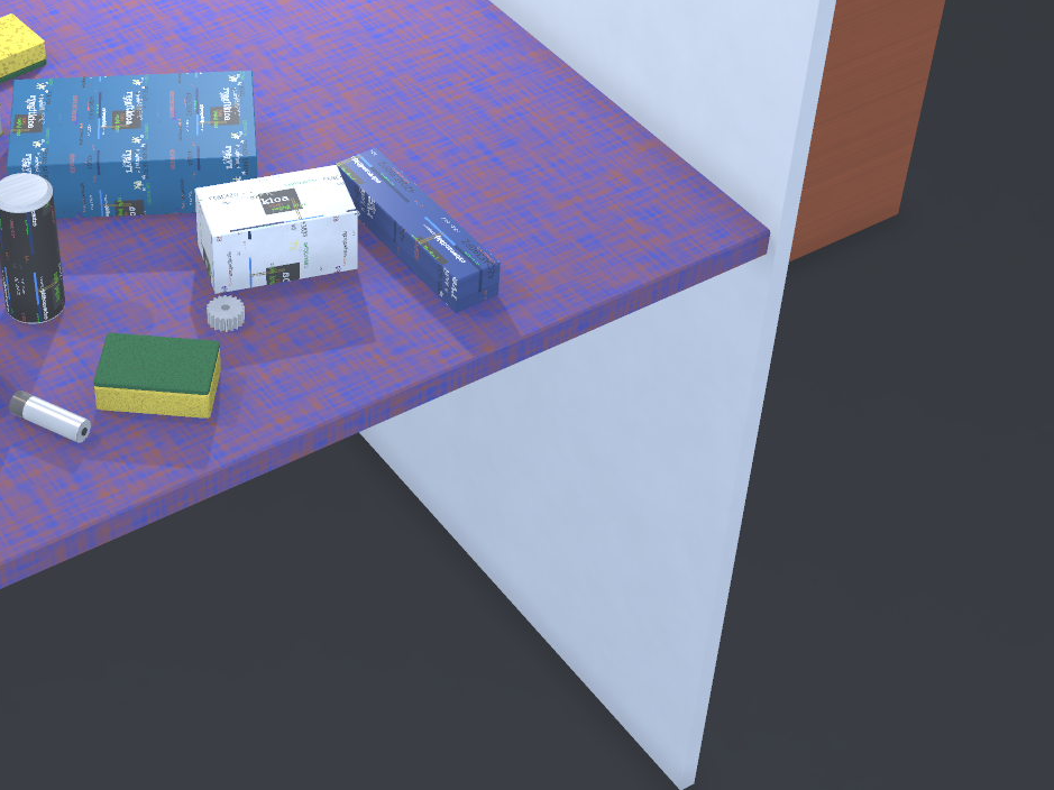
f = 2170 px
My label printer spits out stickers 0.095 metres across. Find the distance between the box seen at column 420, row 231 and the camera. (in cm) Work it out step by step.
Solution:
Actual size ≈ 5.8 cm
Endpoints: (394, 252), (438, 206)
Size in the image = sqrt((438 - 394)^2 + (252 - 206)^2) = 64 px
Distance = focal length * actual size / size in the image = 2170 * 5.8 / 64 = 196.7 cm
